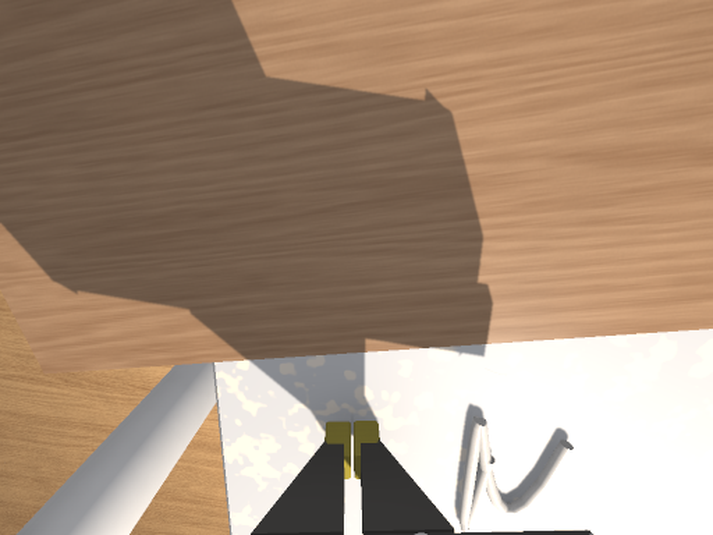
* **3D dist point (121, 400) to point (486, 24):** 129.9 cm
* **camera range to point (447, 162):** 10.5 cm
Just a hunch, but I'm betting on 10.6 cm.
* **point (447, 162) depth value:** 10.5 cm
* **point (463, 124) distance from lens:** 10.1 cm
